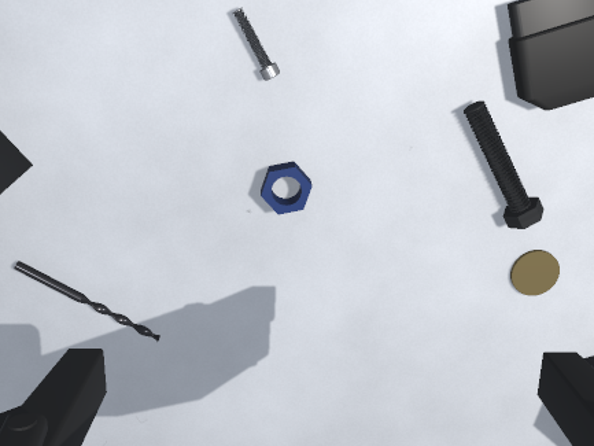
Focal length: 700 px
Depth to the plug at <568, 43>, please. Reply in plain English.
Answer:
Close to 23.4 cm.
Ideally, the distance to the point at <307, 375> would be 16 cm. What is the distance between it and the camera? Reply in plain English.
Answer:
I'd estimate 28.4 cm.
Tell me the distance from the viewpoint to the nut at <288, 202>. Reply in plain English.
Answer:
25.4 cm from the camera.
